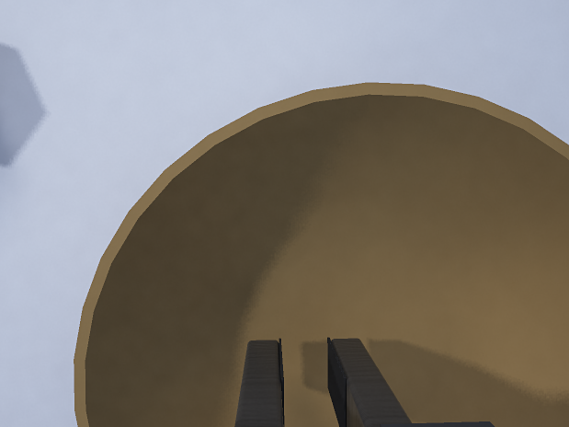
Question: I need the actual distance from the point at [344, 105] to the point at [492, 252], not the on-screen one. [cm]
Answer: 7.3 cm

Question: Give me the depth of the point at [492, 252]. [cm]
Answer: 13.3 cm

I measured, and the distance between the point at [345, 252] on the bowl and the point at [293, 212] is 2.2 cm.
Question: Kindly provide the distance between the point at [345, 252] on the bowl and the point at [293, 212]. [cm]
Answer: 2.2 cm

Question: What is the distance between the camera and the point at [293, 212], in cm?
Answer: 12.6 cm

